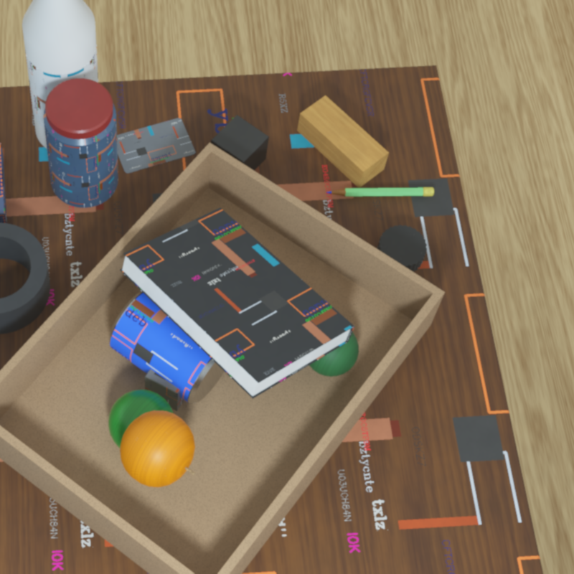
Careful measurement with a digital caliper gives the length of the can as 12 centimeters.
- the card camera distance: 149 centimeters
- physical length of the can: 12 centimeters
